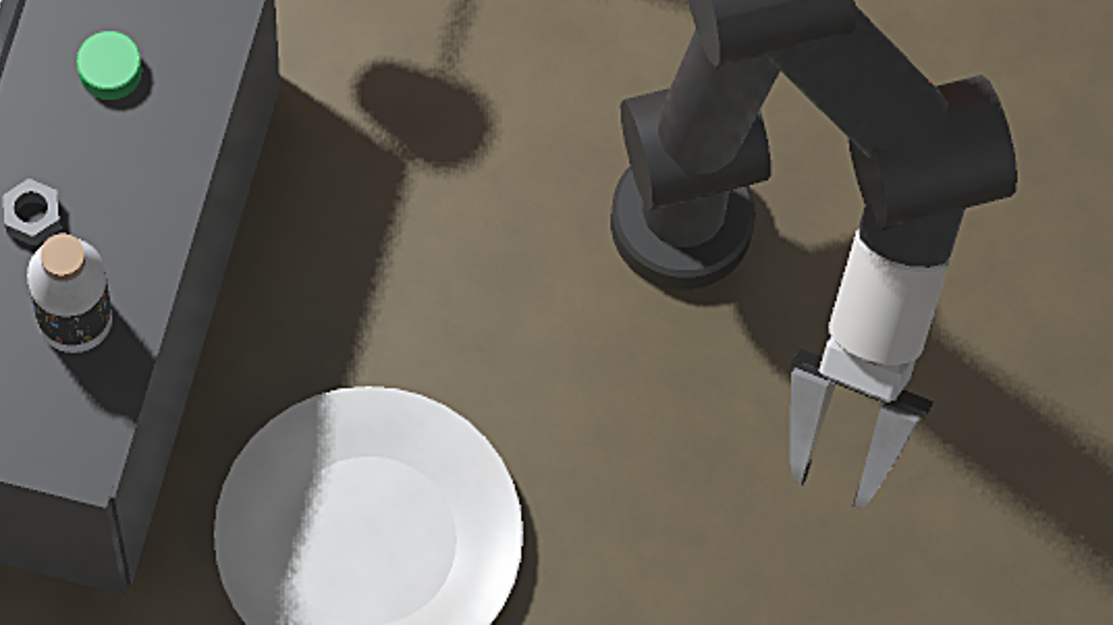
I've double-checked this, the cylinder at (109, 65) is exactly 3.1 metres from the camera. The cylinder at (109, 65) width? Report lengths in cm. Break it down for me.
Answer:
Distance from the camera = 310.0 cm (given)
Edge pixels: (77, 65), (140, 65)
Apparent size = 140 - 77 = 63 px
Focal length ≈ 4360 px
Actual size = distance from the camera · apparent size / focal length = 310.0 · 63 / 4360 = 4.5 cm
